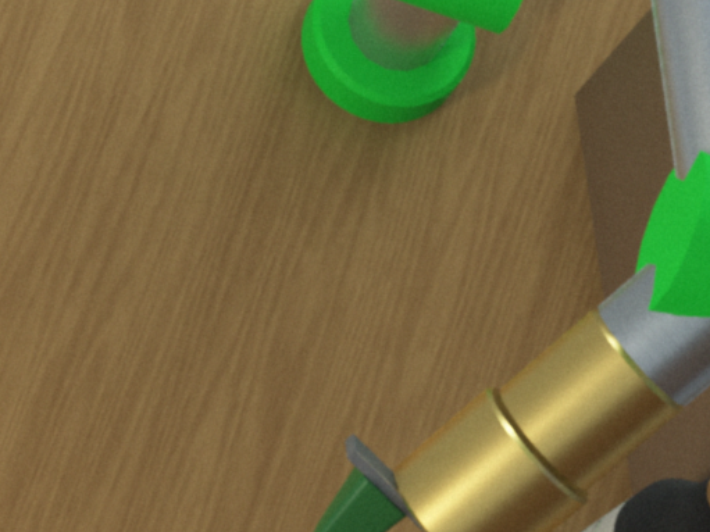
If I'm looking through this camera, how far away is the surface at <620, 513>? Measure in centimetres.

153

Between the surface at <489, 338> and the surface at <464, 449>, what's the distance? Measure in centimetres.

40

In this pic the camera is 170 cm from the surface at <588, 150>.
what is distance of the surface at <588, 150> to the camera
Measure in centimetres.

170

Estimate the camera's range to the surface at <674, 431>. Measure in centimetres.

158

